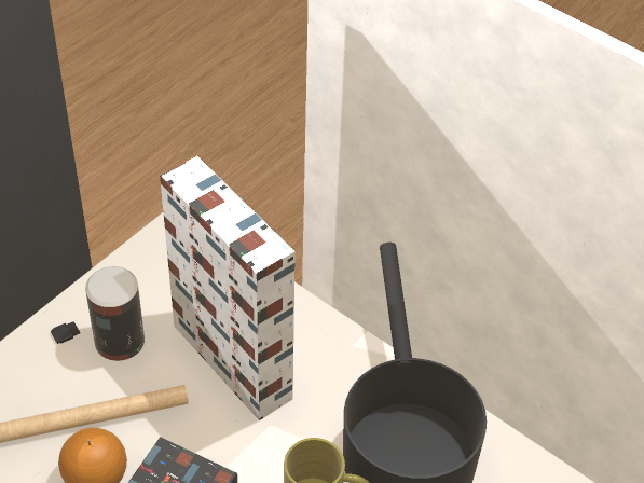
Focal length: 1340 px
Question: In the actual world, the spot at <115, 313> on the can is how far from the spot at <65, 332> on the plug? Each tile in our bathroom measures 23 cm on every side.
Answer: Estimated: 13 cm.

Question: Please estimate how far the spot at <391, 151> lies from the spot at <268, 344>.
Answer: They're about 56 cm apart.

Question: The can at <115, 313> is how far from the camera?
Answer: Roughly 167 cm from the viewpoint.

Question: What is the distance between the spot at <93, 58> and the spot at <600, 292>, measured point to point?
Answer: About 193 cm apart.

